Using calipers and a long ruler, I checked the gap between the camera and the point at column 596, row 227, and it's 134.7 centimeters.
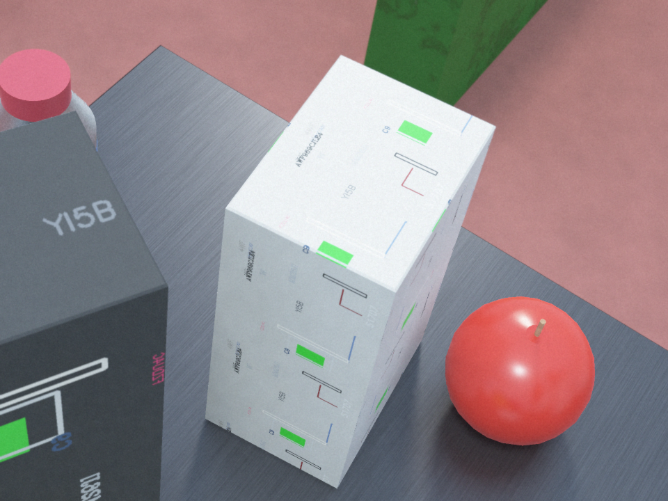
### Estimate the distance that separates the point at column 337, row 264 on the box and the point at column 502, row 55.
It comes to 118.5 centimeters.

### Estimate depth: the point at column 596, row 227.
Based on your figure, 134.7 centimeters.

